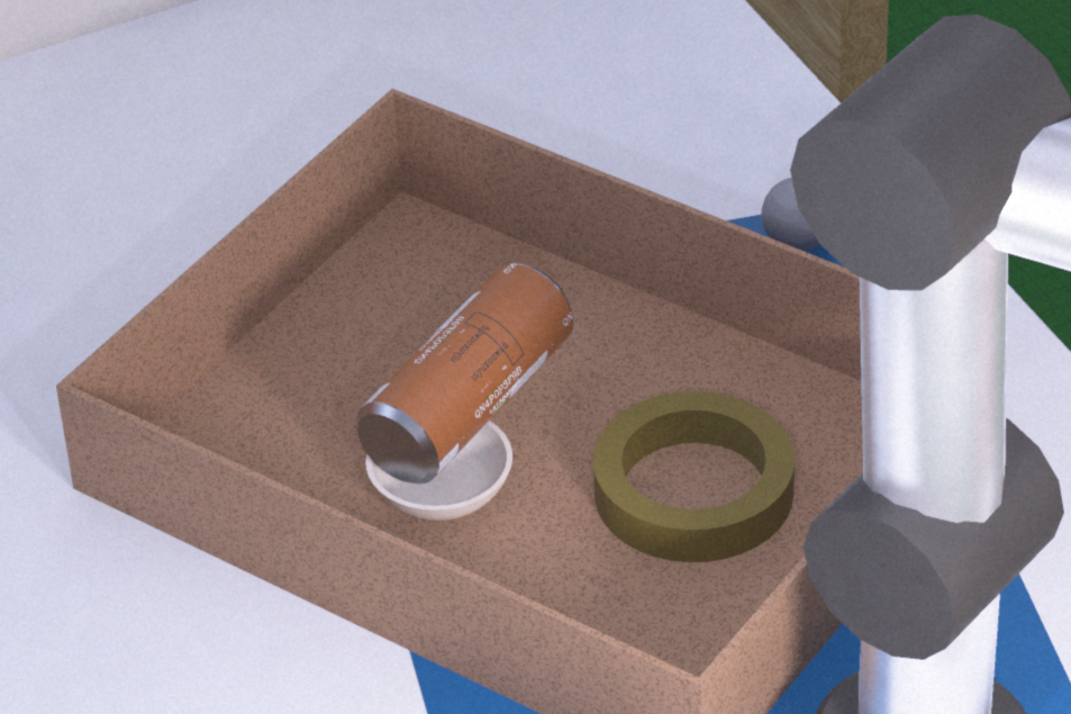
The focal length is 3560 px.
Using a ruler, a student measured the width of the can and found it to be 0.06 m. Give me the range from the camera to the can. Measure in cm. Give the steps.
Real size ≈ 6.0 cm (your figure)
Opposite edges: (430, 338), (501, 408)
Size in pixels = √((501 - 430)² + (408 - 338)²) = 100 px
Distance from the camera = focal length × real size / size in pixels = 3560 × 6.0 / 100 = 213.6 cm
